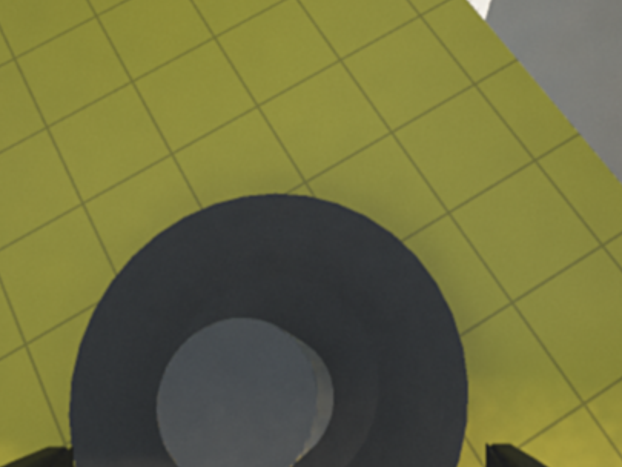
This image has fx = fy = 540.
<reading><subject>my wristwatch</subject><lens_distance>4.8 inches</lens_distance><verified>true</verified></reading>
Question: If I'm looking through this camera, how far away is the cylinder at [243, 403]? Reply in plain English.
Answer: Close to 7.4 inches.

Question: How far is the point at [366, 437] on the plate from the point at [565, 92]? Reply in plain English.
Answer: approx 28.5 inches

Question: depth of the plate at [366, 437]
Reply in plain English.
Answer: 9.5 inches.

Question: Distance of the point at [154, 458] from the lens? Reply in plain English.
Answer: 9.6 inches, roughly.

